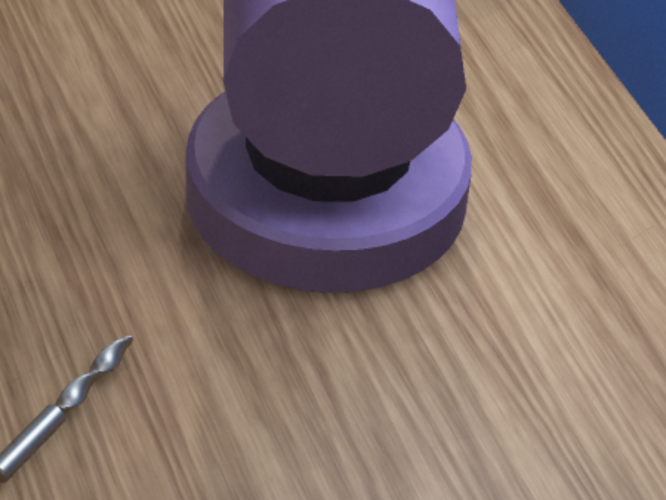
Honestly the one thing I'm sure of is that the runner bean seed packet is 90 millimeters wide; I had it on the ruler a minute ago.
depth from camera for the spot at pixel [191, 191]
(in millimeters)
978 millimeters
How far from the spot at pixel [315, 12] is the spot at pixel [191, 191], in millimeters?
150 millimeters
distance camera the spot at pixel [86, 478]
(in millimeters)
868 millimeters
